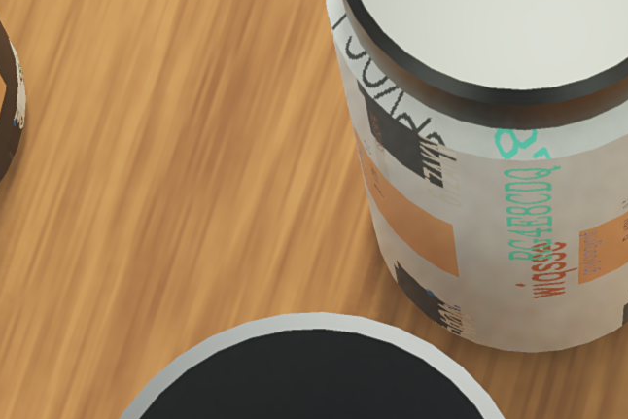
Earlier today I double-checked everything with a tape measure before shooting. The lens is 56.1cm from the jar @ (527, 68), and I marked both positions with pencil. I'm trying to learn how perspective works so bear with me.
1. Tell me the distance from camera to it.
56.1cm.
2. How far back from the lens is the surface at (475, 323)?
71.6cm.
